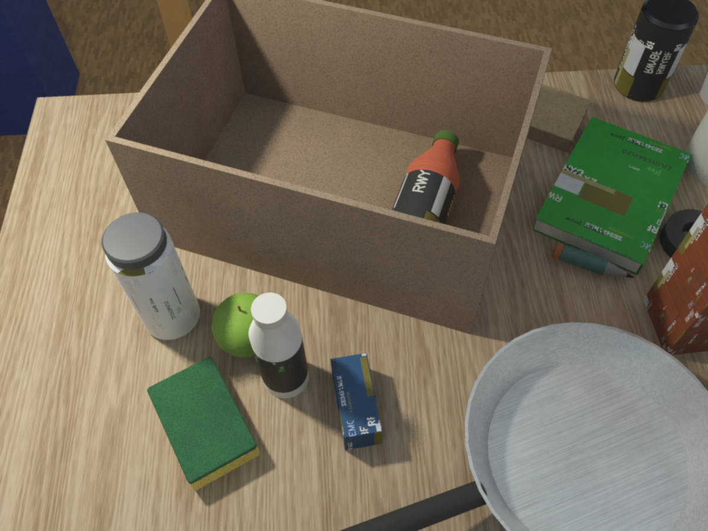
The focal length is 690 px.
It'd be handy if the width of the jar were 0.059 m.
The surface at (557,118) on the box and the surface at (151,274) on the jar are 0.536 m apart.
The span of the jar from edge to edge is 0.058 m.
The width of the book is 0.124 m.
